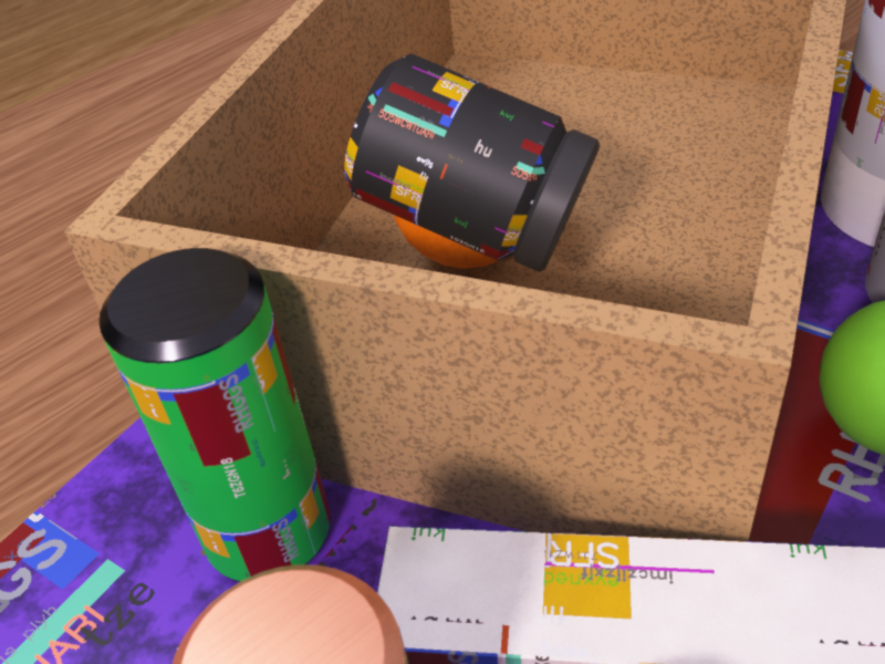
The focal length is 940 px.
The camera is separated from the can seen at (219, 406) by 11.9 inches.
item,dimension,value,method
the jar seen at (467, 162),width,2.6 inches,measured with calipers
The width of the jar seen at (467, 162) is 2.6 inches.
